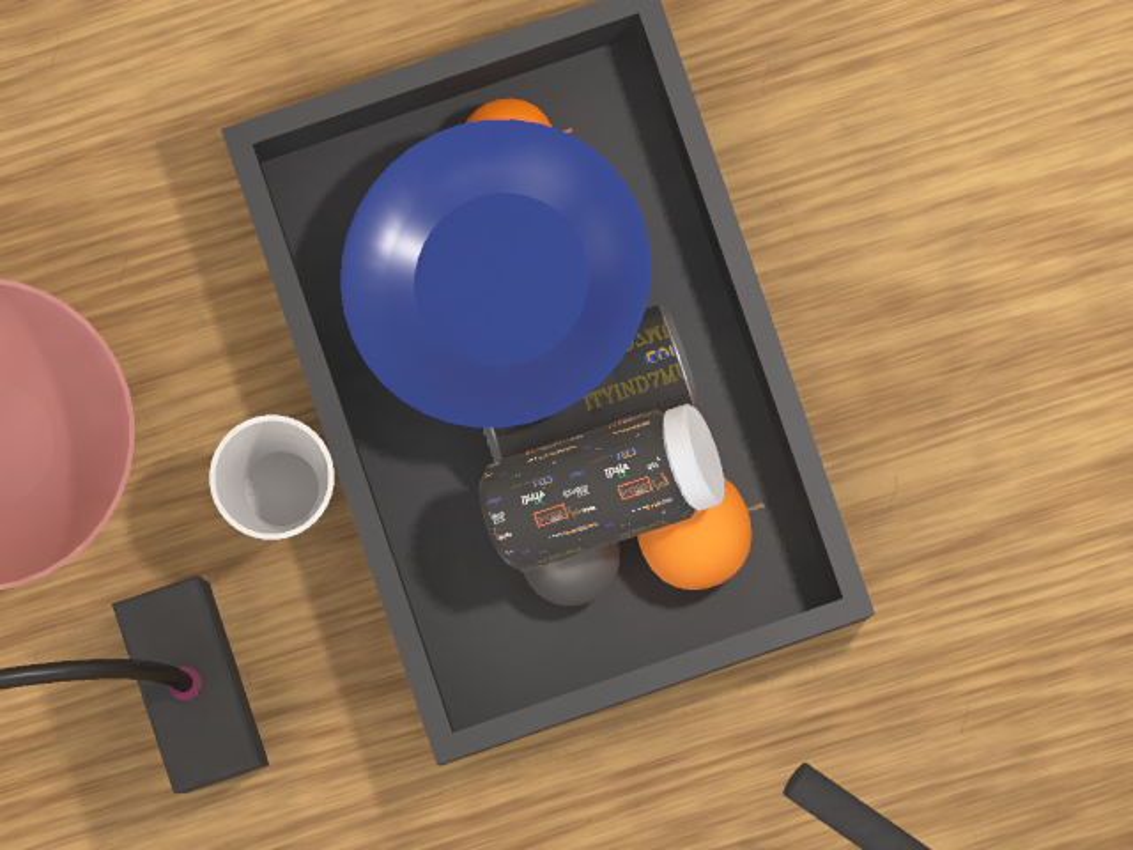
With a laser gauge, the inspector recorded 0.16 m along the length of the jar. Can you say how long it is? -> 0.16 m
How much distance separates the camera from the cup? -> 3.05 m
